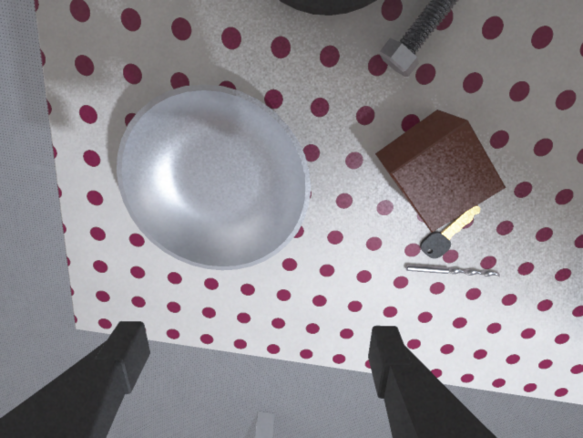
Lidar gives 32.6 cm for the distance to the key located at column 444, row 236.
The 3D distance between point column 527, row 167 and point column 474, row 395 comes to 205.5 cm.
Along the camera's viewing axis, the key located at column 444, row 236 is 32.6 cm out.
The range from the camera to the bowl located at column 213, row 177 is 30.8 cm.
